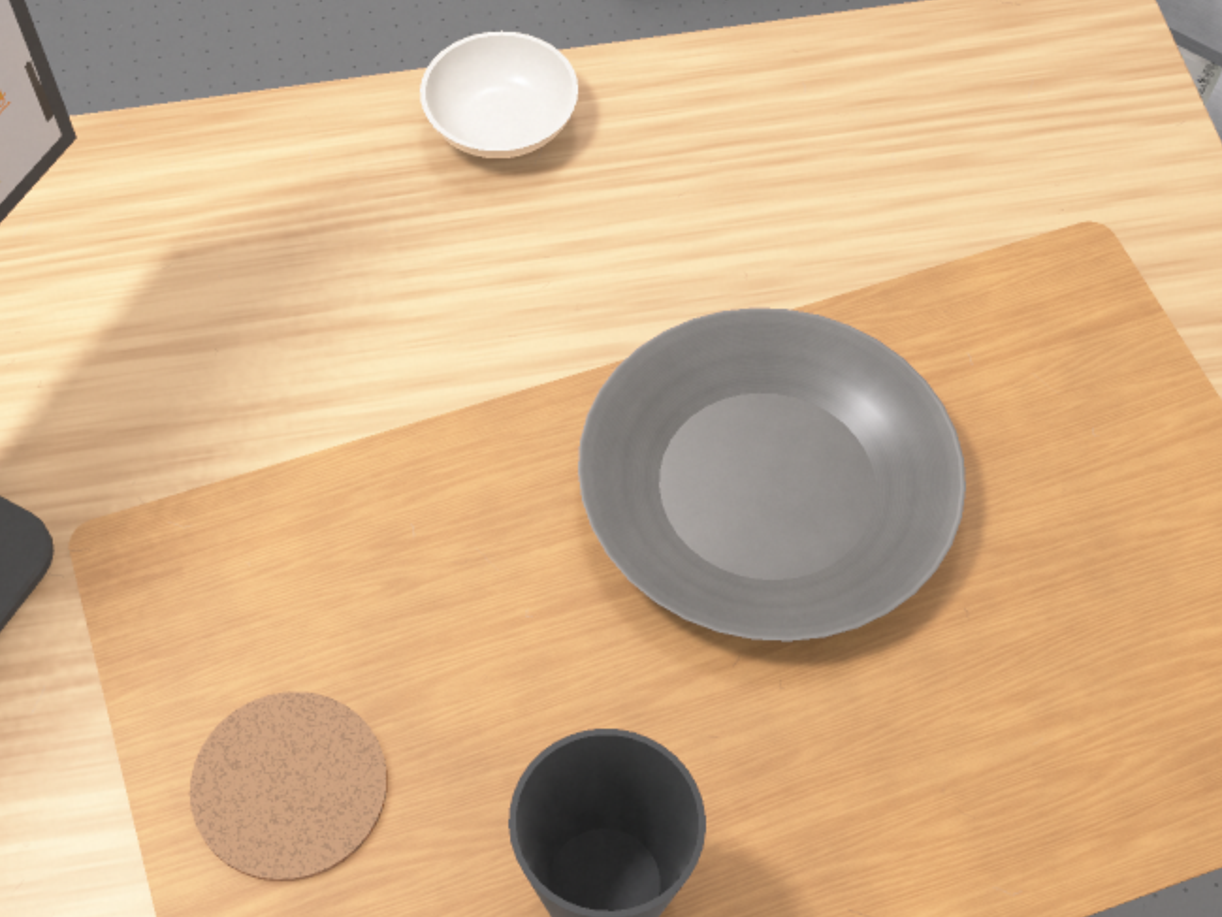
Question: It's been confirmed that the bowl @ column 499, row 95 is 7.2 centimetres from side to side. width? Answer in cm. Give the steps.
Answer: Actual size ≈ 7.2 cm (as stated)
There's nothing to calculate: the width is 7.2 cm.
